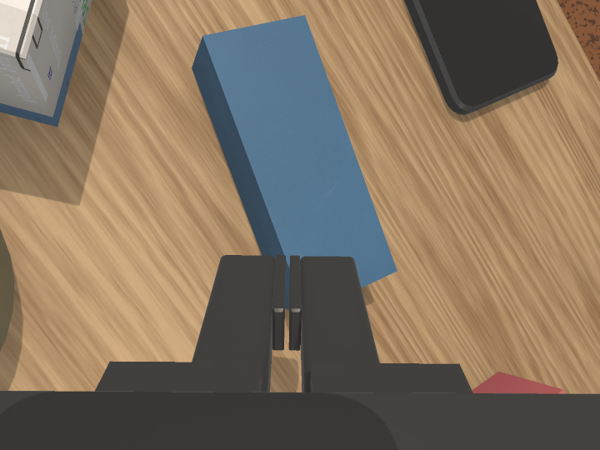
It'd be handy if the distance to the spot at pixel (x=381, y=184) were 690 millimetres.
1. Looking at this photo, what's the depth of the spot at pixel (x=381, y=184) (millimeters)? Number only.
207
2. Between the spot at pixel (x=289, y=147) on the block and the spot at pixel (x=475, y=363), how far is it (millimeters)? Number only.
138
